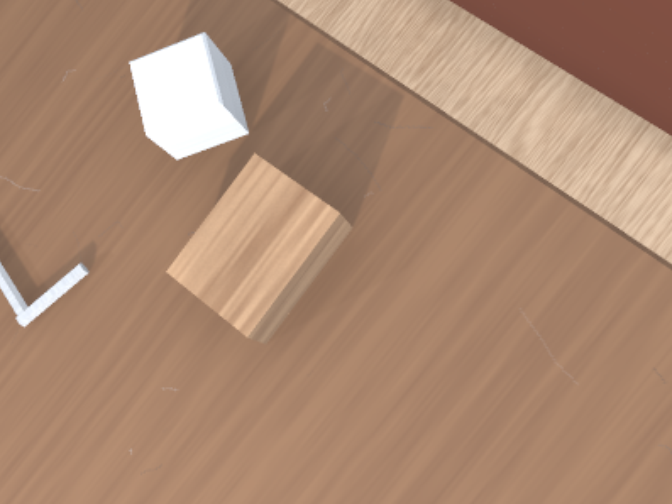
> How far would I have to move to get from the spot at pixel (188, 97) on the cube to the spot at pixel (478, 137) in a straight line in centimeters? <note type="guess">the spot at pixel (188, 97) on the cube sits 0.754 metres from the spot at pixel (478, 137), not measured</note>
roughly 9.4 centimeters
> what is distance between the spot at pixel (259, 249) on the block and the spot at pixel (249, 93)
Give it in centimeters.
roughly 6.5 centimeters
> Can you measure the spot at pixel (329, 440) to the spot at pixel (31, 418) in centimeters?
roughly 10.7 centimeters
